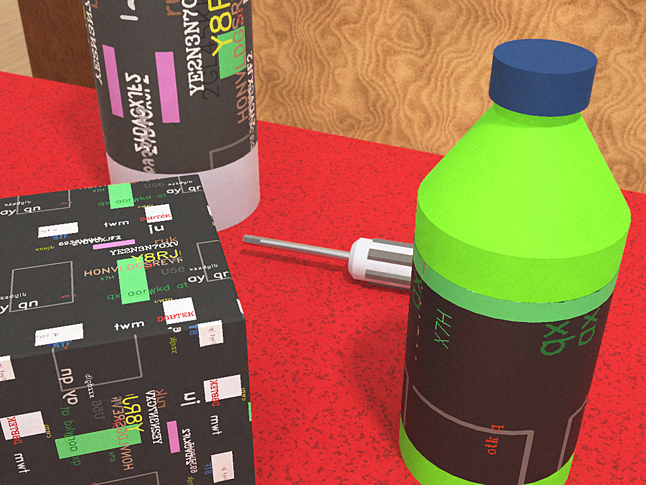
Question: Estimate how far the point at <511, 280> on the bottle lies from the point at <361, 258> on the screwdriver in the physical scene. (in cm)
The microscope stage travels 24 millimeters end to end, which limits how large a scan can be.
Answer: I get 16.9 cm.

